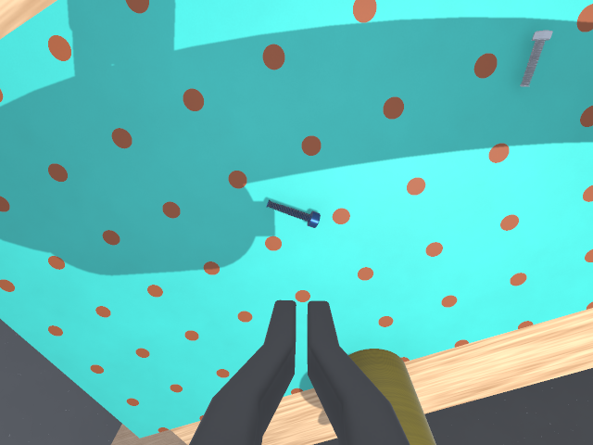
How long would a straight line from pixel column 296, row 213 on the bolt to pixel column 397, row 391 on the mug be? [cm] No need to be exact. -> Roughly 17 cm
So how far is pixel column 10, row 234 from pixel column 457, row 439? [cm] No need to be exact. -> Roughly 64 cm
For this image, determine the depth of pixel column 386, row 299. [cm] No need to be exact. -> Roughly 24 cm
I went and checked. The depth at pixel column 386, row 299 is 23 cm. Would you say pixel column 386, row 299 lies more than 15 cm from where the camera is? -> Yes
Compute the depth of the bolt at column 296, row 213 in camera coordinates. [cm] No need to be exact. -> Roughly 19 cm
